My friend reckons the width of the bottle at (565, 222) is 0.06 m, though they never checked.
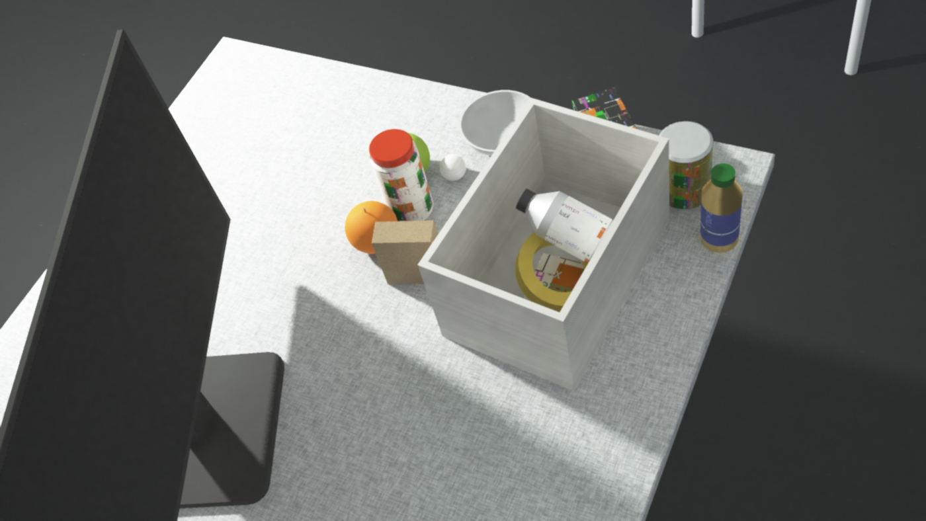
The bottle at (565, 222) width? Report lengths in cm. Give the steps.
Distance from the camera: about 132.7 cm
Endpoints: (548, 241), (572, 198)
Size in the image = sqrt((572 - 548)^2 + (241 - 198)^2) = 49 px
Focal length: about 1050 px
Physical size = distance from the camera * size in the image / focal length = 132.7 * 49 / 1050 = 6.2 cm
